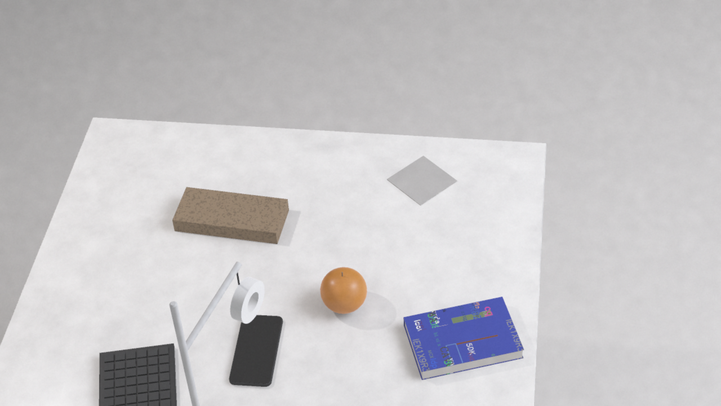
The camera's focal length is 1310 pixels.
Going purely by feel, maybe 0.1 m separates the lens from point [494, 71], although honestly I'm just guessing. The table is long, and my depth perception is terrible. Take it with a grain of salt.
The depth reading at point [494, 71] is 4.2 m.
